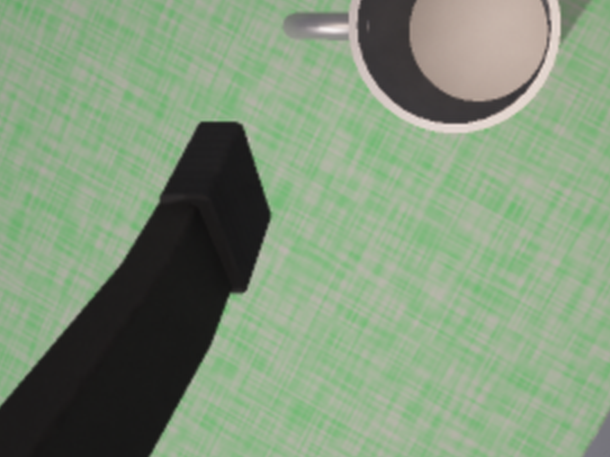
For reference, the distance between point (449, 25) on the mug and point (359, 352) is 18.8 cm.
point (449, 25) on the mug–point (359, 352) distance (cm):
18.8
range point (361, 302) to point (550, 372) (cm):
11
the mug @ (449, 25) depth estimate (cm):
29.9
